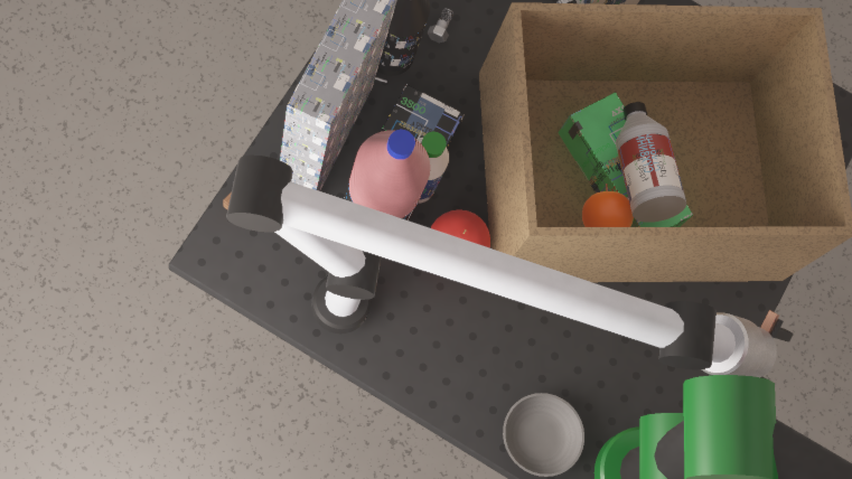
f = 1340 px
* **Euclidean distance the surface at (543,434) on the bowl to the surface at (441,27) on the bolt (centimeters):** 57
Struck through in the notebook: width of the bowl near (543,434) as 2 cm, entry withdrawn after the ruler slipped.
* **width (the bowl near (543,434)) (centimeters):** 10
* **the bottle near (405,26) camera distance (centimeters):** 170
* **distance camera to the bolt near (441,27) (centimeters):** 185
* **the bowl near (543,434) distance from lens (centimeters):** 171
